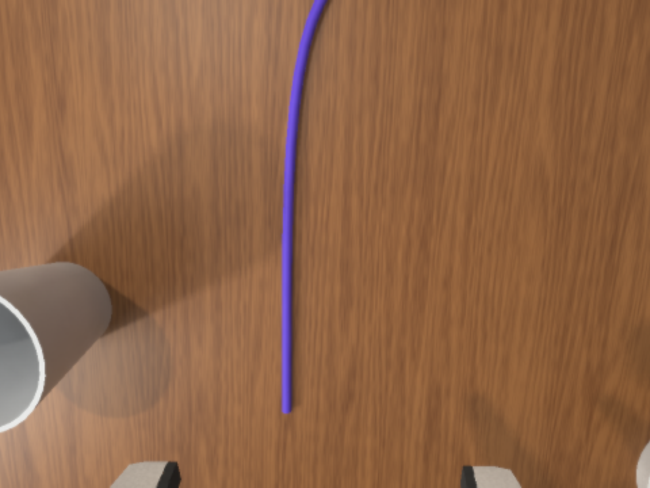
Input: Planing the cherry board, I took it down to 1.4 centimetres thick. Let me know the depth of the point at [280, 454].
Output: 39.2 centimetres
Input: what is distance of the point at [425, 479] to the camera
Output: 38.2 centimetres
